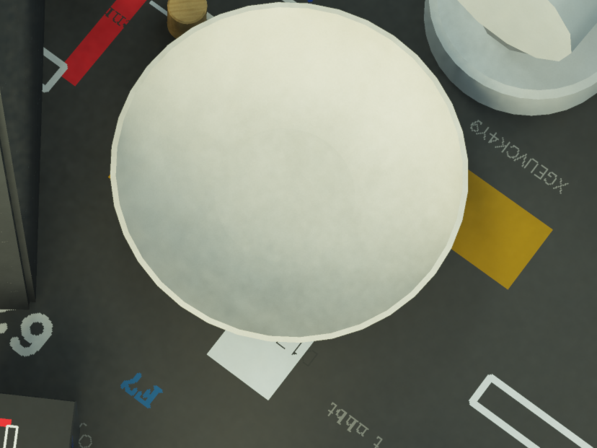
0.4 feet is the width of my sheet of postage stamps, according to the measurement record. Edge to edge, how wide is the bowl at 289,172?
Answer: 0.6 feet
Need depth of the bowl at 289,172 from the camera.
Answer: 4.6 feet
